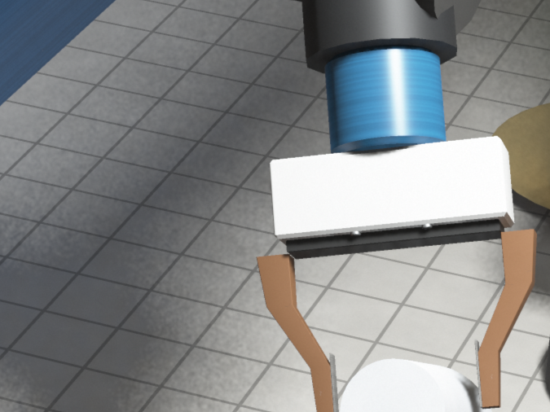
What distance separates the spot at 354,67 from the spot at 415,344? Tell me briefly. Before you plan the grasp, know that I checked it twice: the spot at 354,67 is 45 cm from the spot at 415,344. Taking depth into account, the spot at 354,67 and the spot at 415,344 are 45 cm apart.
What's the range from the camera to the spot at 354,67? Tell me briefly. Relative to the camera, the spot at 354,67 sits at a depth of 110 cm.
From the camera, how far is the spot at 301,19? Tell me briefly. The camera is separated from the spot at 301,19 by 190 cm.
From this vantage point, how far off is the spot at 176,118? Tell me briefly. The camera is separated from the spot at 176,118 by 176 cm.
